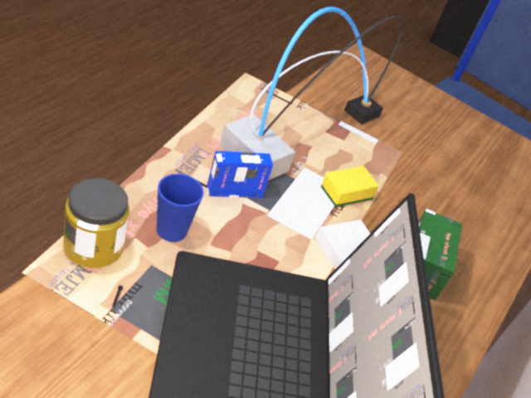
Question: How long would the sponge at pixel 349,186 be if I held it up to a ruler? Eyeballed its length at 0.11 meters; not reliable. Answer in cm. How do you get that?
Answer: Distance from the camera: about 125.9 cm
Endpoints: (324, 191), (374, 181)
Size in the image = sqrt((374 - 324)^2 + (191 - 181)^2) = 51 px
Focal length: about 700 px
Actual size = distance from the camera * size in the image / focal length = 125.9 * 51 / 700 = 9.2 cm
